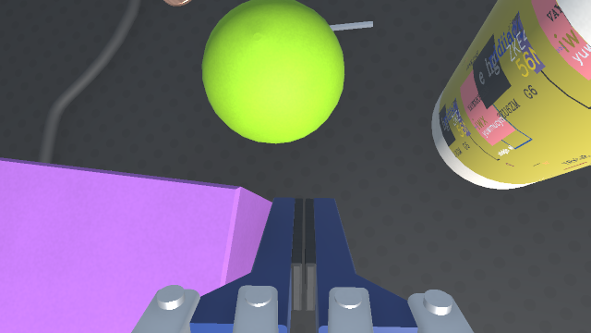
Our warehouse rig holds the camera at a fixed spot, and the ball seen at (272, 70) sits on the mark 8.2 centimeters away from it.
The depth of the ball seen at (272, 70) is 8.2 centimeters.
